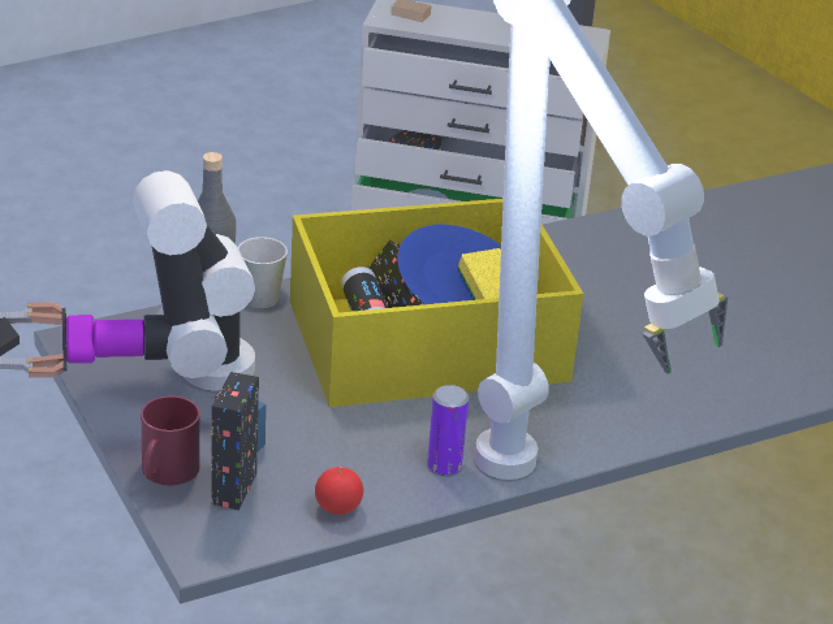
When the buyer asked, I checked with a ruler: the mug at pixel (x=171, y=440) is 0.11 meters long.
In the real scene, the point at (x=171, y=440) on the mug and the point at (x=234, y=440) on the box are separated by 0.1 meters, point to point.
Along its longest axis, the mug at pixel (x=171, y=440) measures 0.11 meters.
